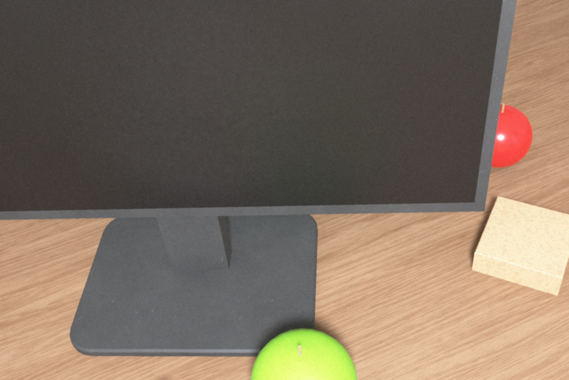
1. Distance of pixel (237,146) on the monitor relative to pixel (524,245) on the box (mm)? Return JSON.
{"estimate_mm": 283}
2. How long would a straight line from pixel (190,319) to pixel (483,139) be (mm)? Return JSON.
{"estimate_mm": 296}
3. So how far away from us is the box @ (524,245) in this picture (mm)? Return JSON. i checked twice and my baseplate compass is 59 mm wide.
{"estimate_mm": 635}
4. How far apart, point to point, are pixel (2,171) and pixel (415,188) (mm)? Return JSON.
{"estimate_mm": 339}
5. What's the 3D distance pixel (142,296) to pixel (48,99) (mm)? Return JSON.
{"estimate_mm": 212}
